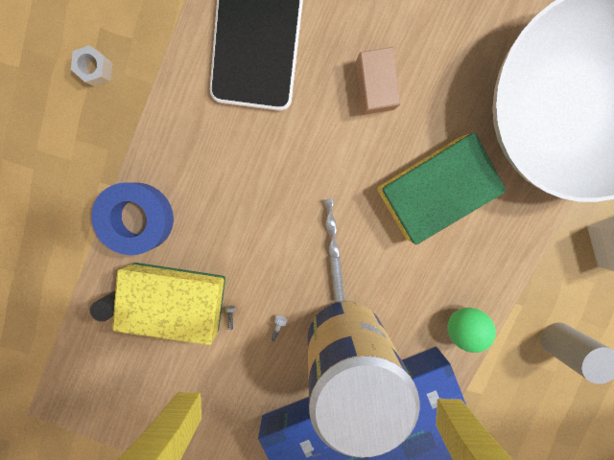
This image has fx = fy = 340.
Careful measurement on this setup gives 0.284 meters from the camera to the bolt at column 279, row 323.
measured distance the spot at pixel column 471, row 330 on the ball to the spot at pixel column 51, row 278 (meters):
0.351
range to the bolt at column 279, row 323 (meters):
0.284
